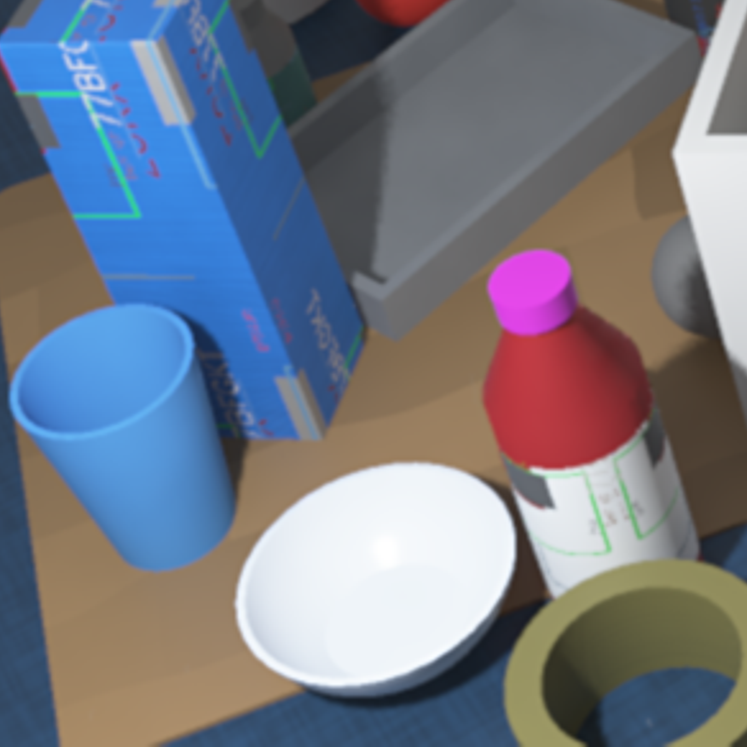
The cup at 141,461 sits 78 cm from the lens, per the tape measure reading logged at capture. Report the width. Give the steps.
Distance = 78.0 cm (given)
Opposite edges: (69, 488), (202, 388)
Apparent span = sqrt((202 - 69)^2 + (488 - 388)^2) = 166 px
Focal length ≈ 2640 px
Real span = distance * apparent span / focal length = 78.0 * 166 / 2640 = 4.9 cm
